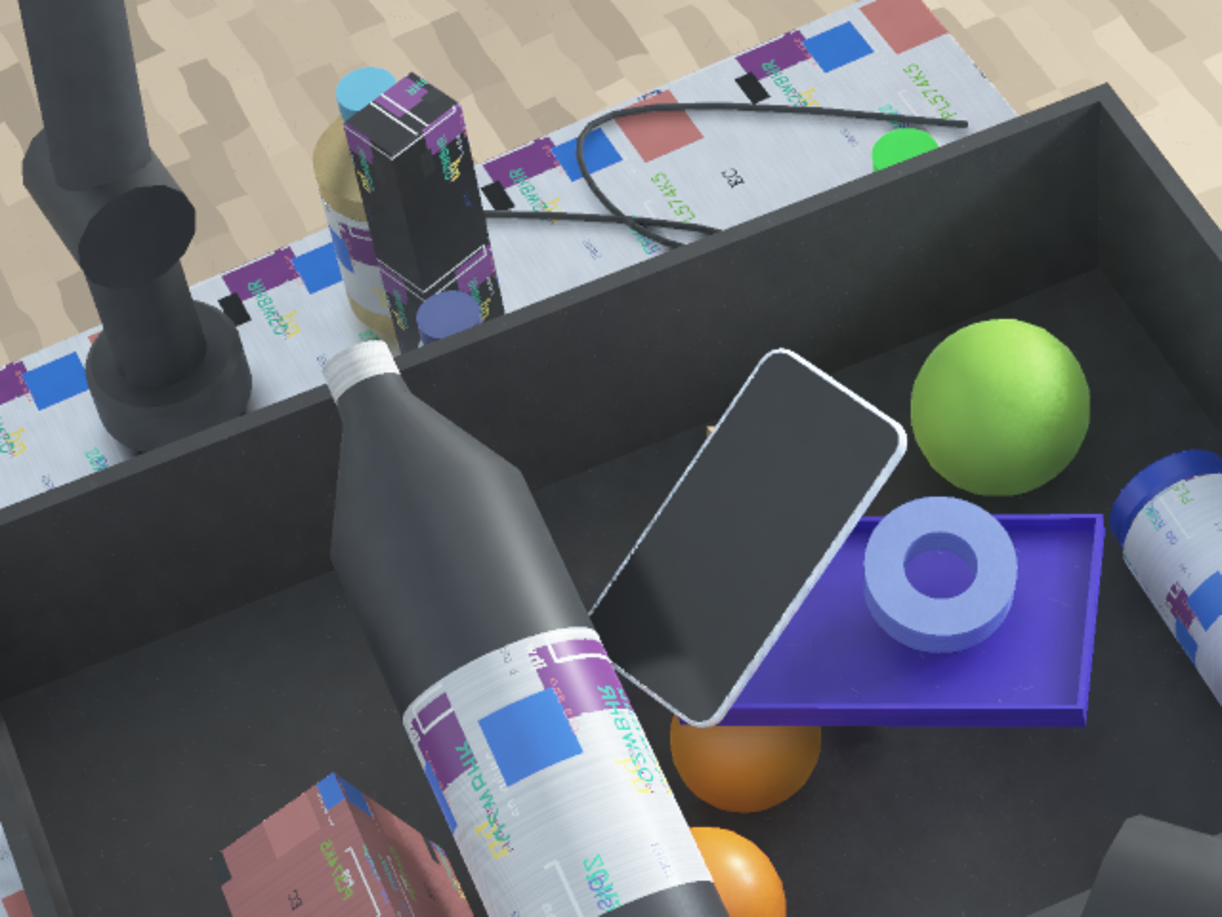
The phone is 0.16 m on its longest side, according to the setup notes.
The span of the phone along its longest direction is 0.16 m.
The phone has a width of 0.08 m.
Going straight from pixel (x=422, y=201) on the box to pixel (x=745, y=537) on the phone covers 0.25 m.
